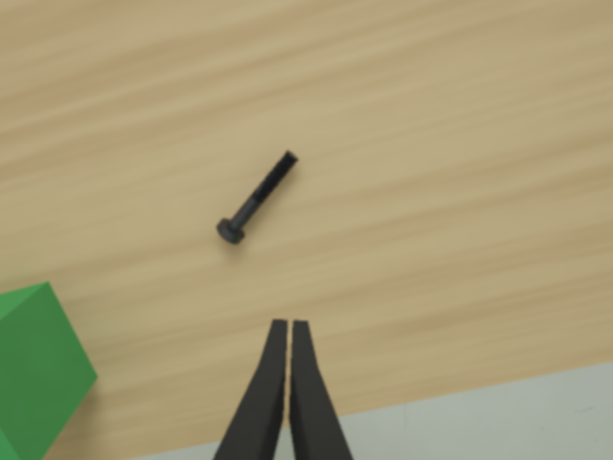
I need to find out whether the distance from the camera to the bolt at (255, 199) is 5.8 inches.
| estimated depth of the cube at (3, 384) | 4.8 inches |
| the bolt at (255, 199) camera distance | 5.1 inches |
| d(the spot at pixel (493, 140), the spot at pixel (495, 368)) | 3.3 inches |
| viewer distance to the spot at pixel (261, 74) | 4.9 inches |
